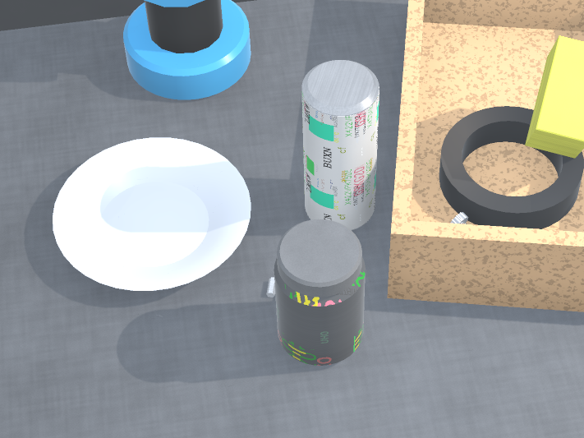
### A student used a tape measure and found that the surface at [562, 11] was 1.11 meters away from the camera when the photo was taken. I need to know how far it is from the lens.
That's given as 1.11 meters.

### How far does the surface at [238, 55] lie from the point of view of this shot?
The depth is 1.078 meters.

